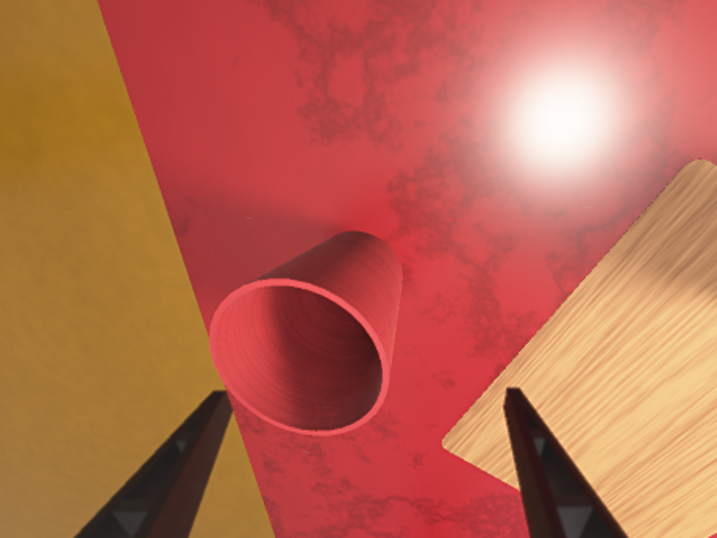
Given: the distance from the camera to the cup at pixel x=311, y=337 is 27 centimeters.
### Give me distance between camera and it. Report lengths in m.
0.27 meters

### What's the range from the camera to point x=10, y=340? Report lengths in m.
1.643 meters

